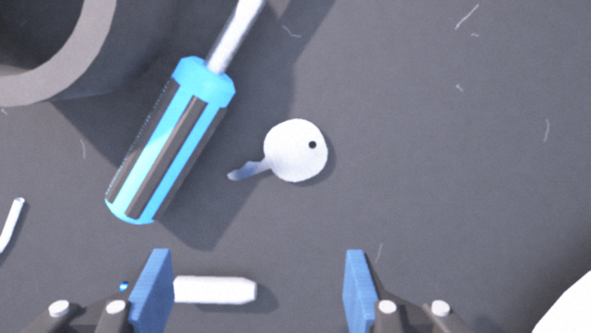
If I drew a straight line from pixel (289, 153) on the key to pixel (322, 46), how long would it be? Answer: 49 mm.
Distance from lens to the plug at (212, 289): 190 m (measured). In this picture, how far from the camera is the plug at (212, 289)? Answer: 190 m can't be right. It looks like about 193 mm.
